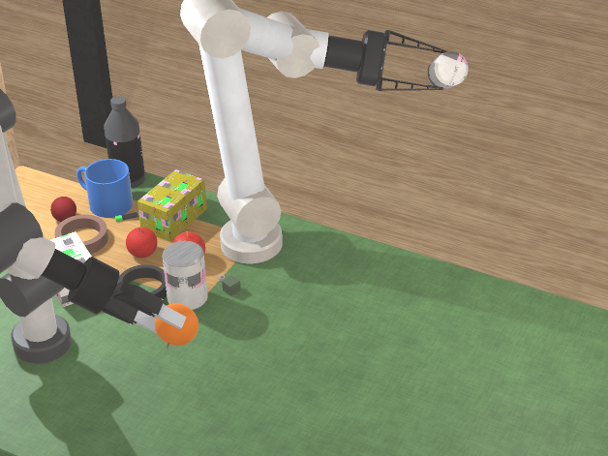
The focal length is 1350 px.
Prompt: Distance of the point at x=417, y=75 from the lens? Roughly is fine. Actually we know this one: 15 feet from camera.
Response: 15 feet

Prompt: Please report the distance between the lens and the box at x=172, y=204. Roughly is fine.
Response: about 8 feet

